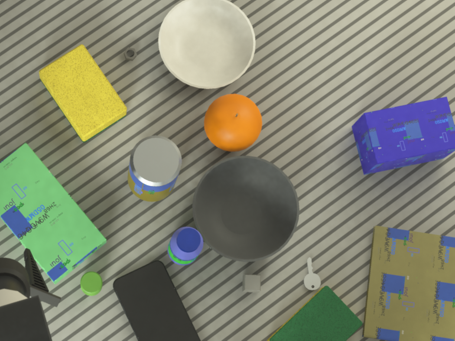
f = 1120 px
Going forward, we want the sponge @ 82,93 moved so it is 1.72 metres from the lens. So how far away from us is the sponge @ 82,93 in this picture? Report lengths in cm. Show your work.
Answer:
True size ≈ 11.5 cm
Edges: (59, 58), (106, 127)
Size in the image = √((106 − 59)² + (127 − 58)²) = 83 px
Distance from the camera = focal length × true size / size in the image = 1120 × 11.5 / 83 = 155.2 cm
